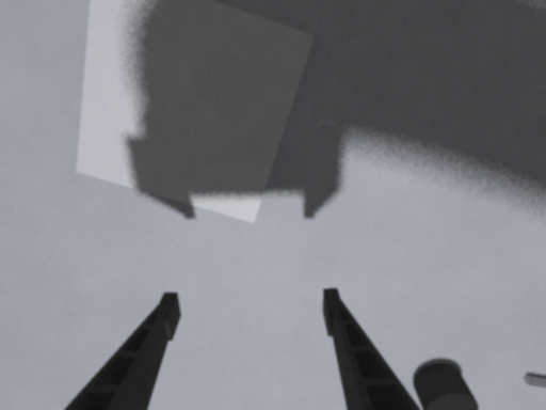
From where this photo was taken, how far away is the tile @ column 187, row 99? approx. 169 millimetres
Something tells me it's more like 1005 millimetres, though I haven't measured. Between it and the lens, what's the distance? approx. 169 millimetres
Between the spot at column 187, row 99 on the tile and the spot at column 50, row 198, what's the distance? approx. 101 millimetres
